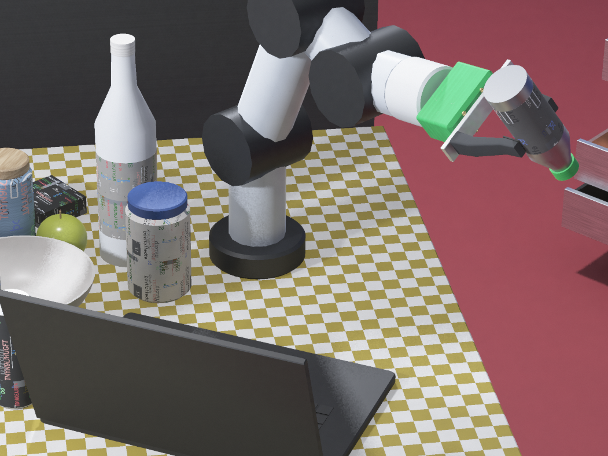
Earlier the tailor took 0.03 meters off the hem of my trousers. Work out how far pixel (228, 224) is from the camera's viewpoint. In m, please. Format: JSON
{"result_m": 2.79}
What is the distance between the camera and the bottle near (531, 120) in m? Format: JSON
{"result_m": 2.28}
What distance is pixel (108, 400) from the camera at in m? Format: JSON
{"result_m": 2.38}
